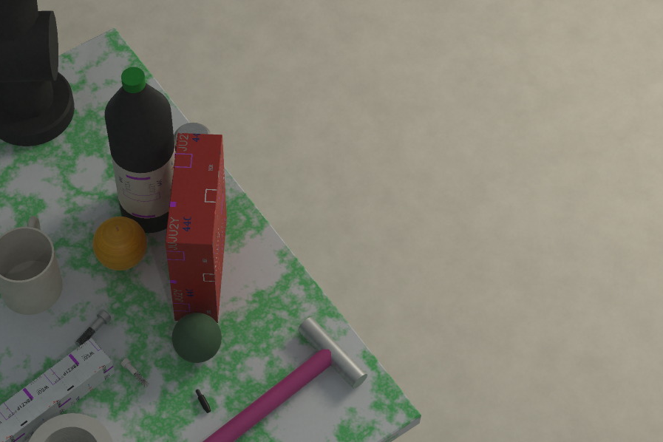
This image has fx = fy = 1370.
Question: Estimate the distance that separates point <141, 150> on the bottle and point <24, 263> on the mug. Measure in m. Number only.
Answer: 0.28

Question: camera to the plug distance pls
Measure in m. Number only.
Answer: 1.8

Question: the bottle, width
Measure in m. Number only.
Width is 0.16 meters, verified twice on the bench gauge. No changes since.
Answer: 0.16

